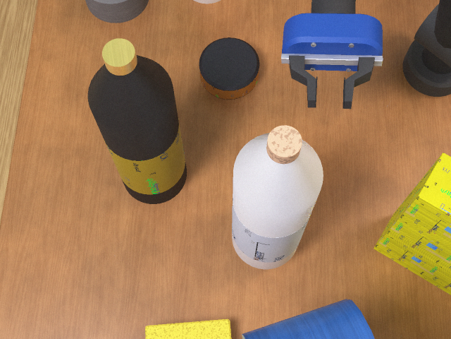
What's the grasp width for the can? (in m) 0.082 m
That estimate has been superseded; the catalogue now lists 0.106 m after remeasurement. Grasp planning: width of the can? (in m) 0.106 m
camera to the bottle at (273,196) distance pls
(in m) 0.769 m
